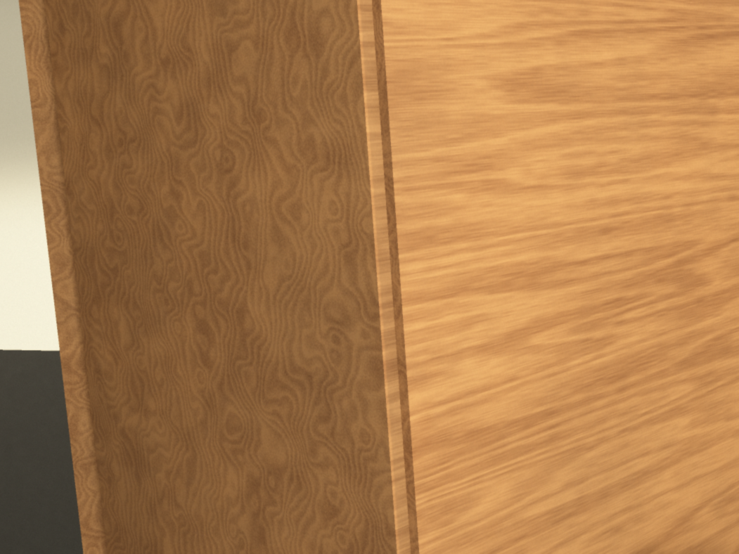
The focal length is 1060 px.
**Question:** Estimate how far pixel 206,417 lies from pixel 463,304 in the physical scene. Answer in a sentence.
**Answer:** The 3D distance between pixel 463,304 and pixel 206,417 comes to 0.107 metres.

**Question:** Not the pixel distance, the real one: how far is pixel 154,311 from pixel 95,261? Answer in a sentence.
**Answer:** Pixel 154,311 and pixel 95,261 are 0.043 metres apart.

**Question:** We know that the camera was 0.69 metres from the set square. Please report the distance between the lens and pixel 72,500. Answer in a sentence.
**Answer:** Along the camera's viewing axis, pixel 72,500 is 3.605 metres out.

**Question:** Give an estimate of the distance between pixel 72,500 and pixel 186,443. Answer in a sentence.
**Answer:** As the crow flies, pixel 72,500 to pixel 186,443 is 3.441 metres.

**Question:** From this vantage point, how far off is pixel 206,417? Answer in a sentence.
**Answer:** Along the camera's viewing axis, pixel 206,417 is 0.352 metres out.

